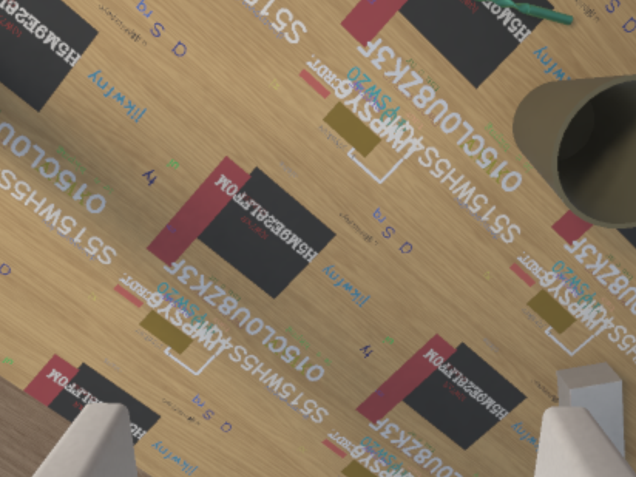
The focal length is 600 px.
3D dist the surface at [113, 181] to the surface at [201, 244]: 8.1cm
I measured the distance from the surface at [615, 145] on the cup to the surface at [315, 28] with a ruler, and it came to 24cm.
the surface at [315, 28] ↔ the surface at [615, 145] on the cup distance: 24cm
